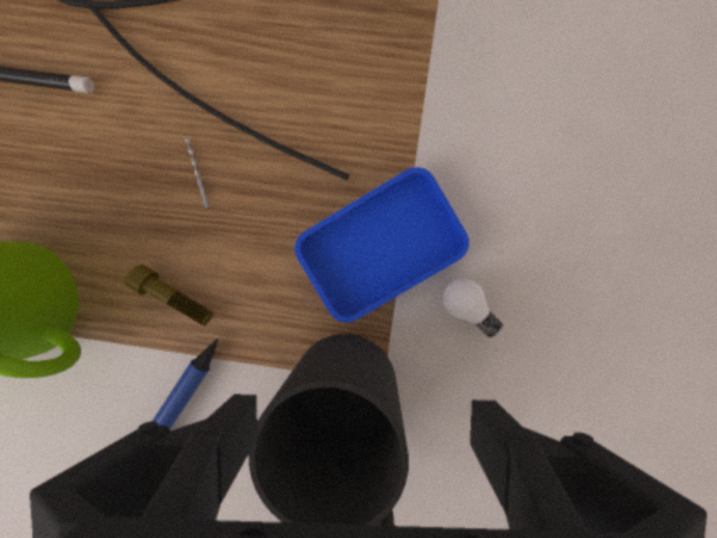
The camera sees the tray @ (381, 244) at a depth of 9.9 inches.
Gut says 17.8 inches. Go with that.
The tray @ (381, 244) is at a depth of 9.9 inches.
